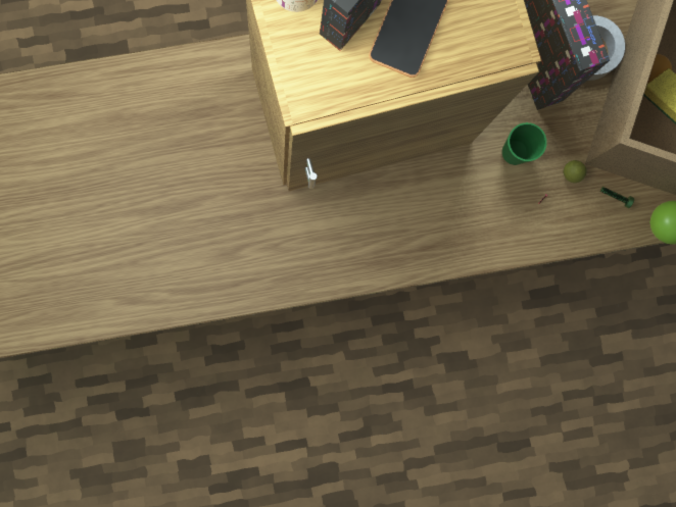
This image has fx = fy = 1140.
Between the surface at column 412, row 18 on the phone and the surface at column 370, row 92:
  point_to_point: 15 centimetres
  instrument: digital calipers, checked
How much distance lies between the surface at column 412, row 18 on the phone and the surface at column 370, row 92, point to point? 15 centimetres.
